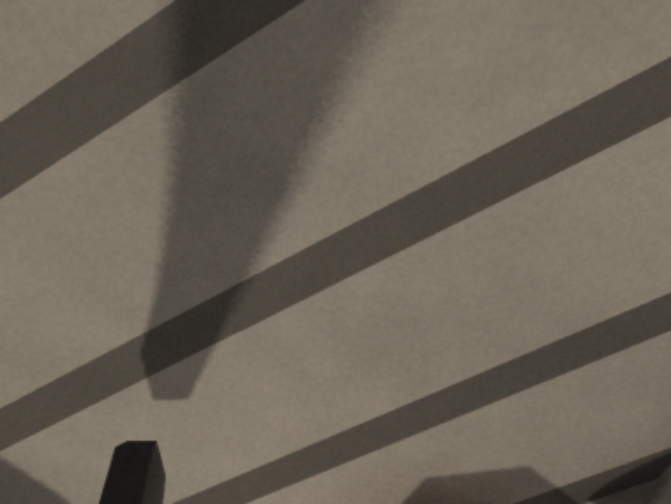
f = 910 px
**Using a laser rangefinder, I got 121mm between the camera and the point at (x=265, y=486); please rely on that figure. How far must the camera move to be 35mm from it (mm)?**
86mm

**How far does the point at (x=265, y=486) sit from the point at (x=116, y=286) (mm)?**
40mm

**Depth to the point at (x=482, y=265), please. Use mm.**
93mm

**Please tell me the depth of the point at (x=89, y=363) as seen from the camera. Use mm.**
103mm

